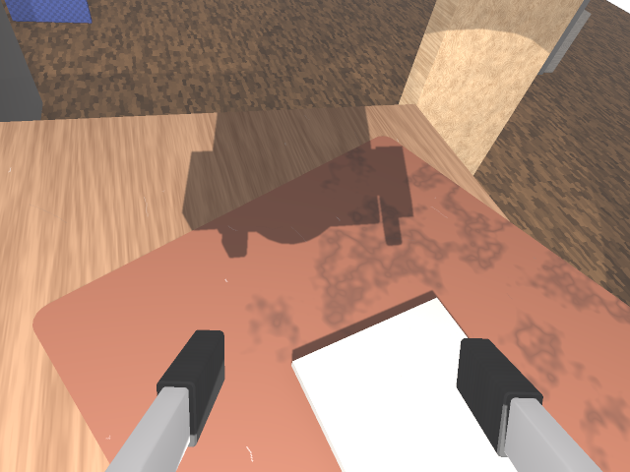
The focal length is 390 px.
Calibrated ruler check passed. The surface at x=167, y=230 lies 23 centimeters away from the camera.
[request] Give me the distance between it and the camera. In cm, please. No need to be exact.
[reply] 23 centimeters.
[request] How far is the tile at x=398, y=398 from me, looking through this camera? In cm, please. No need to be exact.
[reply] Around 18 centimeters.
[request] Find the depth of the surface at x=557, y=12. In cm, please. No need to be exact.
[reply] Around 107 centimeters.
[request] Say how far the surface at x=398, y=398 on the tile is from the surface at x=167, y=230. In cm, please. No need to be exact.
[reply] Around 16 centimeters.
